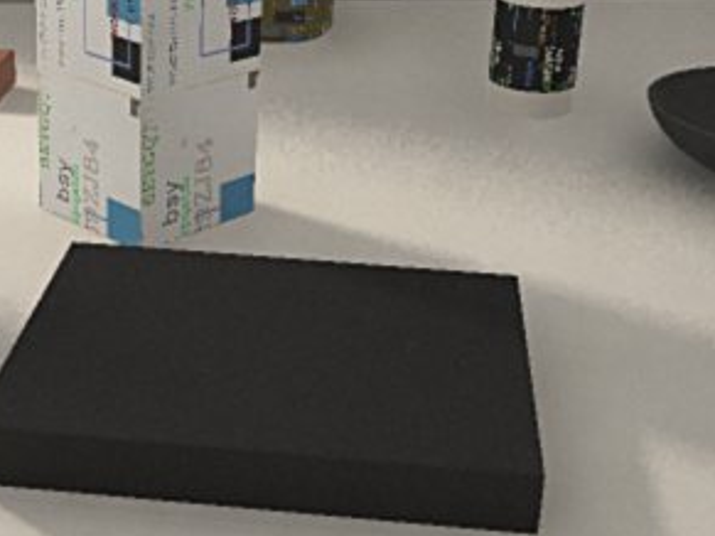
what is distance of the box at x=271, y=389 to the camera 0.49 m, roughly.
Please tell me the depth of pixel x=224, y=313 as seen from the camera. About 0.54 m from the camera.
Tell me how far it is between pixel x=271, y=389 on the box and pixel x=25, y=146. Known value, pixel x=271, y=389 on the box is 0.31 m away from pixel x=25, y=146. The stated value is 0.31 m.
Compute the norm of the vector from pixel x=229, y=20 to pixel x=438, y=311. It comes to 0.17 m.
